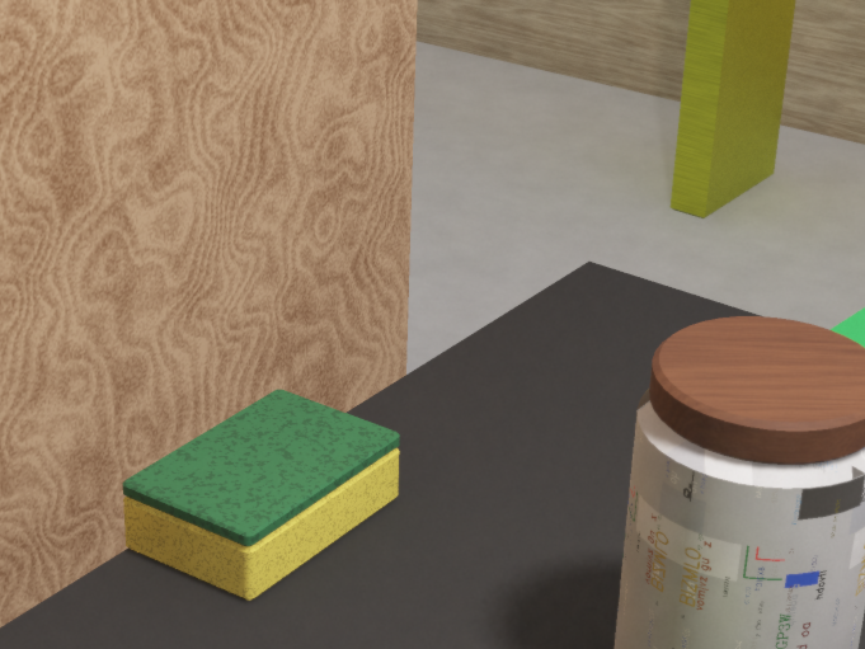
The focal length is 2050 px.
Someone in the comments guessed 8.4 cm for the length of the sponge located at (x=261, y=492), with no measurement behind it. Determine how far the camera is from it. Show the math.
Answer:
True size ≈ 10.4 cm
Edge pixels: (155, 559), (378, 425)
Size in pixels = √((378 − 155)² + (559 − 425)²) = 260 px
Distance = focal length × true size / size in pixels = 2050 × 10.4 / 260 = 82.0 cm
